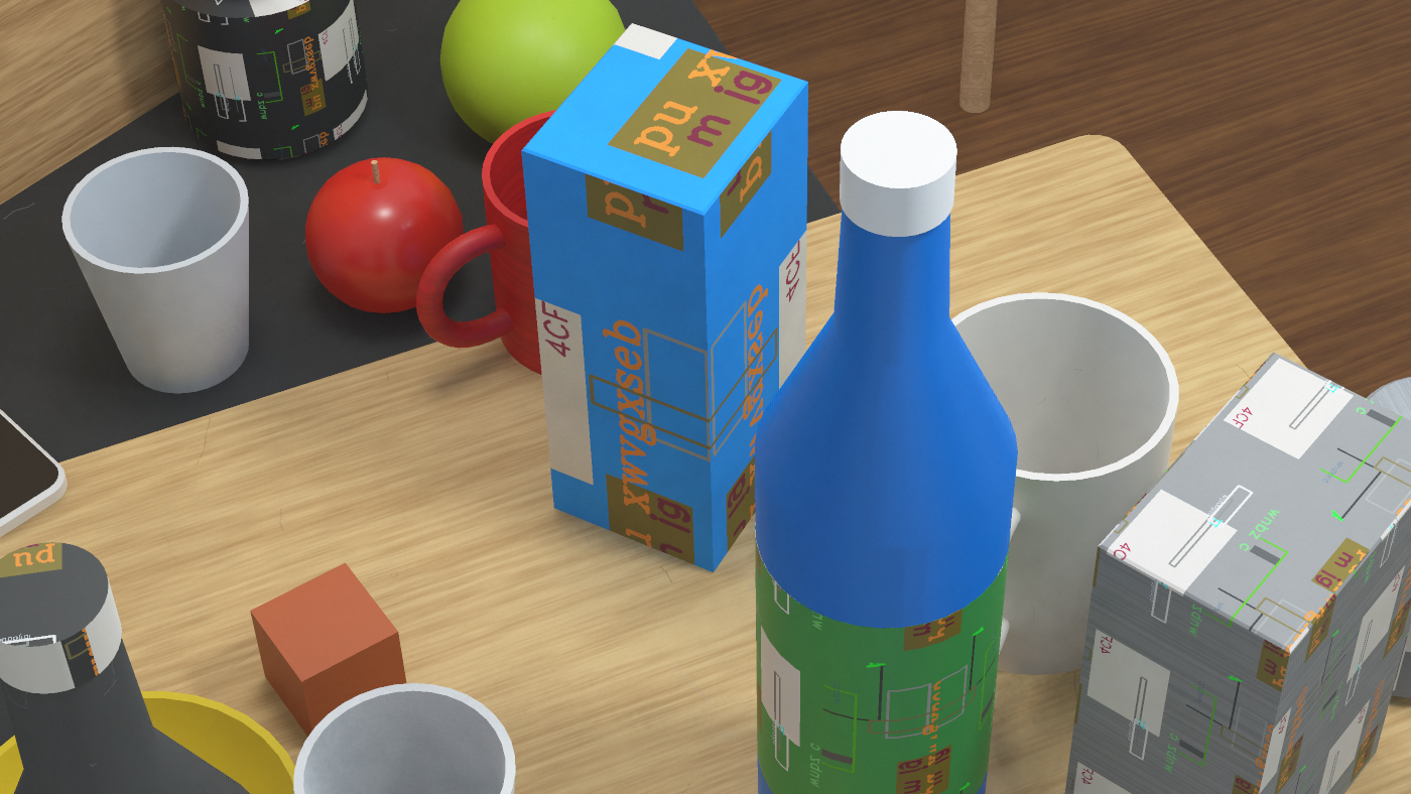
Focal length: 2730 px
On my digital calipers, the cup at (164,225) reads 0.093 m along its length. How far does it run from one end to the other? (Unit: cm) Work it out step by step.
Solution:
True size = 9.3 cm (your figure)
So the length is 9.3 cm.
